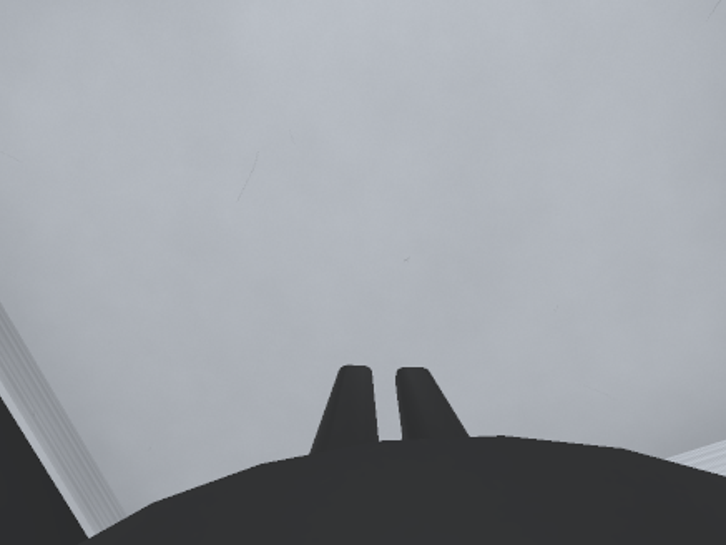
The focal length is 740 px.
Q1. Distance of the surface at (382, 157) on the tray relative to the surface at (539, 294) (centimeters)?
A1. 7.3 centimetres or so.

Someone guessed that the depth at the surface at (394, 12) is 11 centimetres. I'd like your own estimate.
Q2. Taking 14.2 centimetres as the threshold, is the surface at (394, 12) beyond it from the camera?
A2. yes

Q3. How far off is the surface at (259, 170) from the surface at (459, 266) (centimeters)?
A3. Around 7.5 centimetres, point to point.

